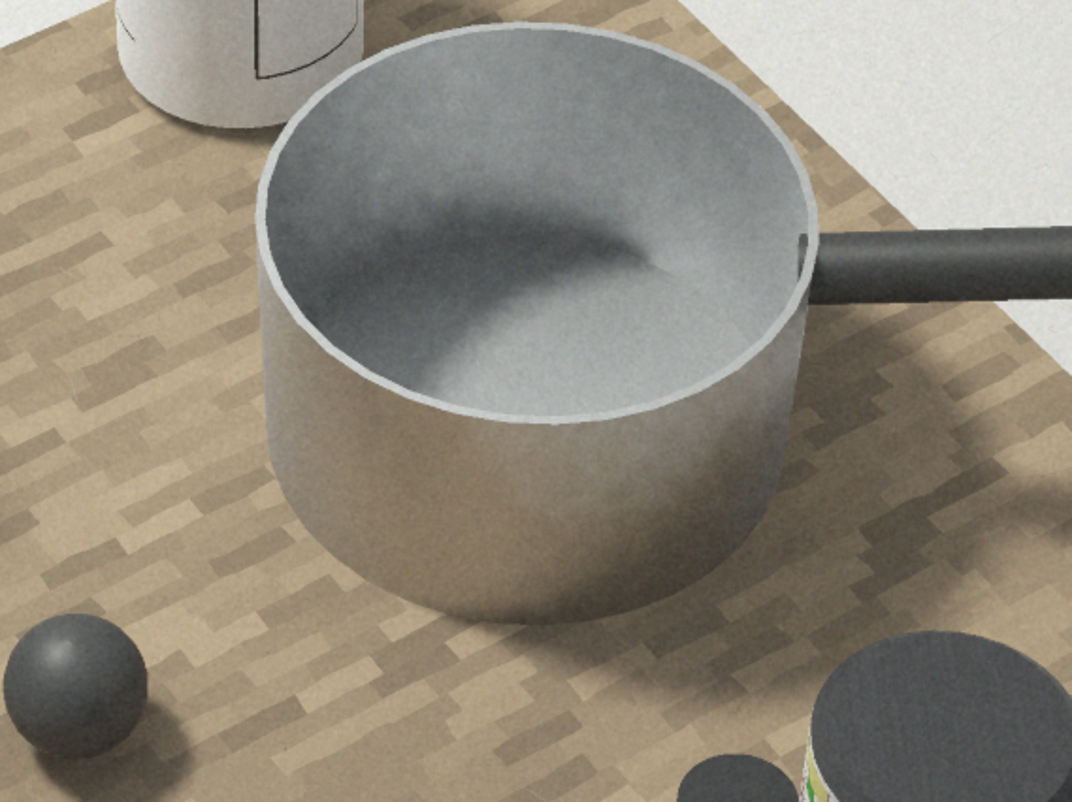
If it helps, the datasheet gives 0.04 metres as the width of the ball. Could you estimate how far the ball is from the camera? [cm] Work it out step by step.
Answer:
True size: about 4.0 cm, as given
Endpoints: (4, 686), (147, 686)
Size in pixels = 147 - 4 = 143 px
Focal length: about 4310 px
Distance = focal length * true size / size in pixels = 4310 * 4.0 / 143 = 120.6 cm
